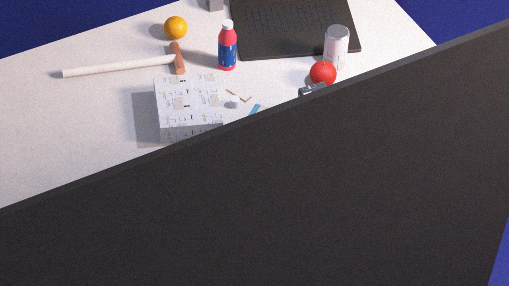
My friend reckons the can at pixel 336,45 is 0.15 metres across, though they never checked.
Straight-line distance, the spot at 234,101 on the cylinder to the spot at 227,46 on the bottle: 0.16 metres.
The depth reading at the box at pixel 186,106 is 3.13 metres.
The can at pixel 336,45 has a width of 0.06 metres.
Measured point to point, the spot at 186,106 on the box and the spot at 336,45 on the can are 0.46 metres apart.
